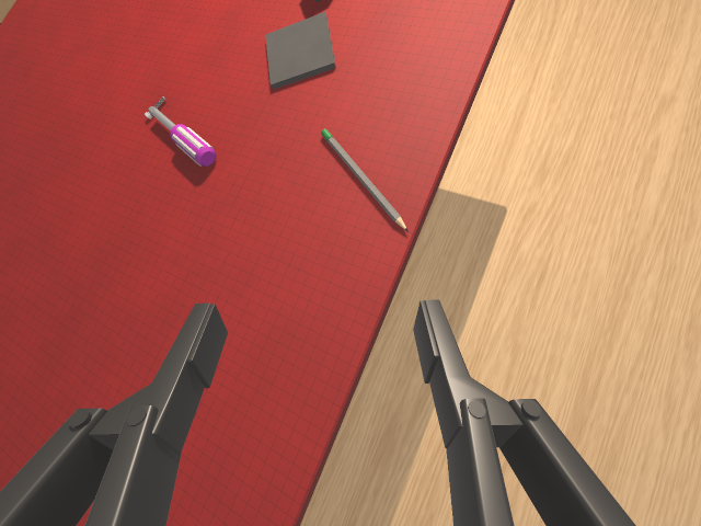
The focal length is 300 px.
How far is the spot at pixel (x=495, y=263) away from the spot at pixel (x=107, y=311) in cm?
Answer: 97.4 centimetres
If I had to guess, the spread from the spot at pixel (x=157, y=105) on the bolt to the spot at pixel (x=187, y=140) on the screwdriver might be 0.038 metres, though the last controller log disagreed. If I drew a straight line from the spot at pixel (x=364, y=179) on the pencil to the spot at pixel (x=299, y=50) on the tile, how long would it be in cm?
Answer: 18.4 centimetres
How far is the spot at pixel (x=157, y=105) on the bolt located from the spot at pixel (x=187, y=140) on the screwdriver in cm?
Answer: 10.6 centimetres
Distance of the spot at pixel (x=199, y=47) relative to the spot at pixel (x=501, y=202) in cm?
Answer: 93.8 centimetres
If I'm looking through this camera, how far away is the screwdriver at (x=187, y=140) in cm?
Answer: 32.6 centimetres
